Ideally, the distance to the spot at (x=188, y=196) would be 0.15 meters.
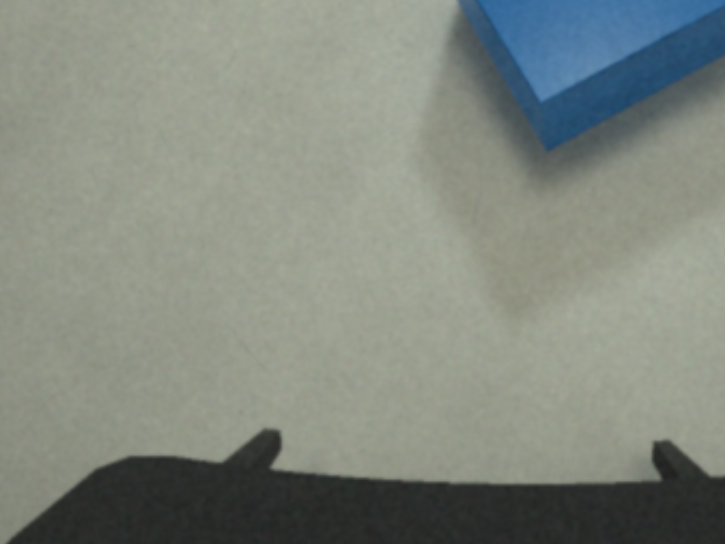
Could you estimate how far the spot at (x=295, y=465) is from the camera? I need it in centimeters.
~18.3 centimetres

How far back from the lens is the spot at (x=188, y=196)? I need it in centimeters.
~20.3 centimetres

